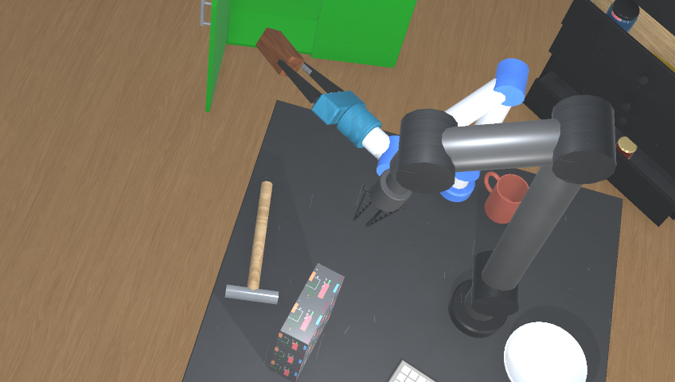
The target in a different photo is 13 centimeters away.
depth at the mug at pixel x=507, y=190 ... 224 centimeters.
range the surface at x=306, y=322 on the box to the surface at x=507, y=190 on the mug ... 67 centimeters.
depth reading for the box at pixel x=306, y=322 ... 180 centimeters.
